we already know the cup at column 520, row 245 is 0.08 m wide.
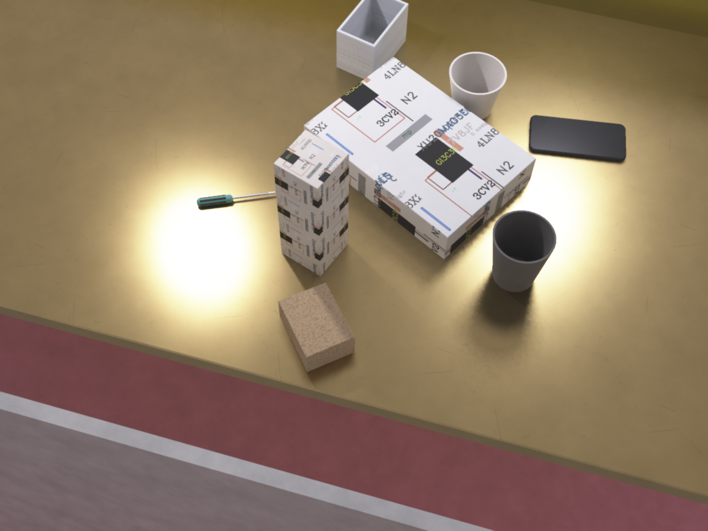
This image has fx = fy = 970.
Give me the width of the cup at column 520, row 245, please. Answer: 0.08 m.
